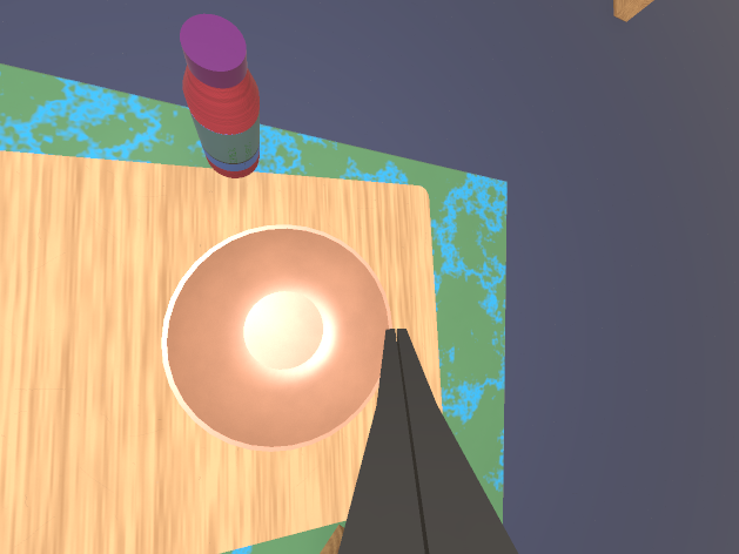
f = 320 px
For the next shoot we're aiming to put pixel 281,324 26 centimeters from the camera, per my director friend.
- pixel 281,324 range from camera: 27 centimeters
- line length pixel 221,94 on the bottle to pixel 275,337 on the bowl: 18 centimeters
